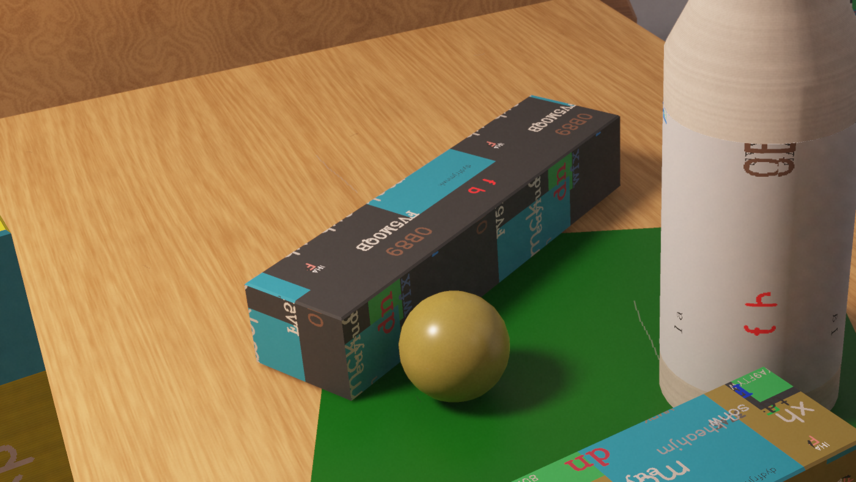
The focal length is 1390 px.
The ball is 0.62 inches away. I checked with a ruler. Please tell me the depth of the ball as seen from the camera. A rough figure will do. I think there's been a mix-up: it looks like 19 inches, not 0.62 inches.
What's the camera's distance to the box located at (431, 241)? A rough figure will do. 21 inches
